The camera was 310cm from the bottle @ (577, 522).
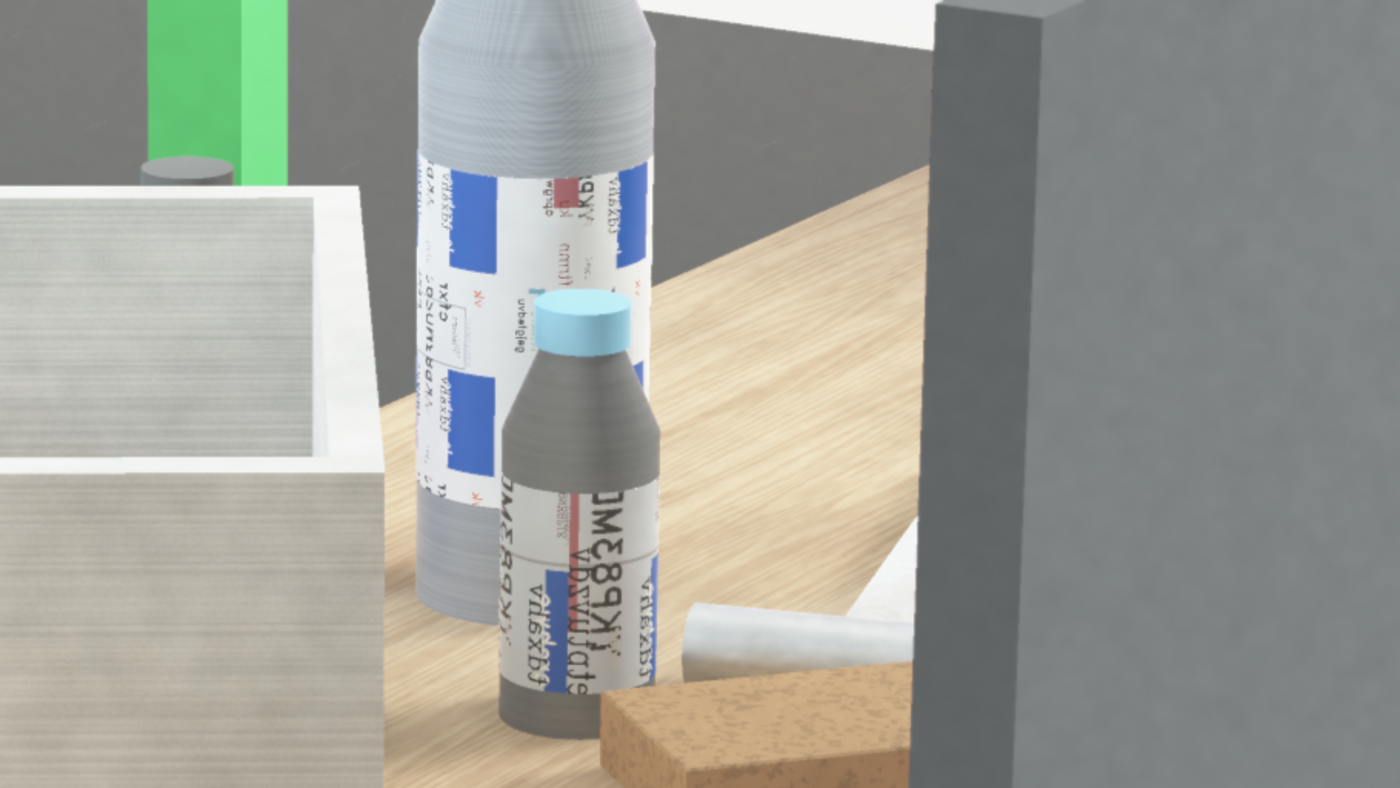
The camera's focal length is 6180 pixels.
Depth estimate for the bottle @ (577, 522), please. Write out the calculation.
Distance from the camera = 310.0 cm (your figure)
Answer: 310.0 cm
